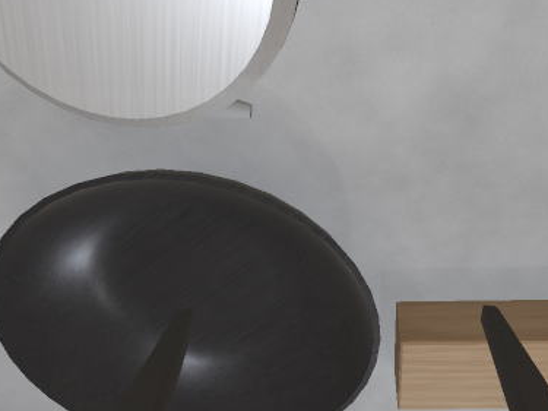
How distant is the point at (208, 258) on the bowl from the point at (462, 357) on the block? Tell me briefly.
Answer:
roughly 13.6 centimeters
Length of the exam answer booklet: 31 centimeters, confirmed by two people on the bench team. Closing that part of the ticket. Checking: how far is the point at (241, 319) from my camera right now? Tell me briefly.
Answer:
Roughly 30.9 centimeters from the viewpoint.
